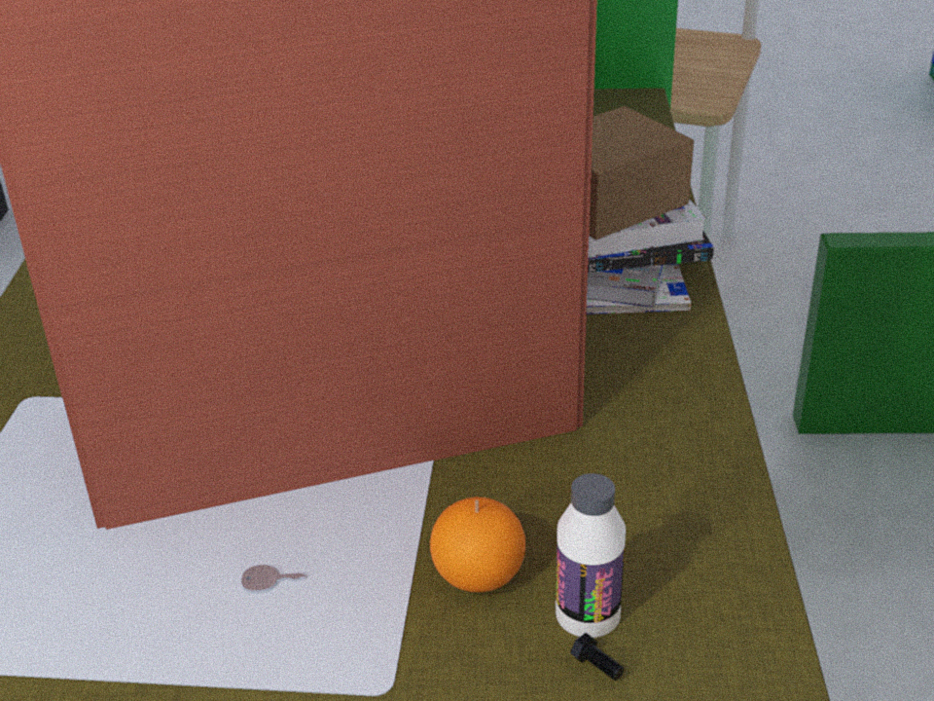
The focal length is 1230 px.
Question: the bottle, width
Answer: 46 mm

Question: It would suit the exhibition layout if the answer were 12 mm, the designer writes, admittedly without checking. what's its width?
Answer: 46 mm

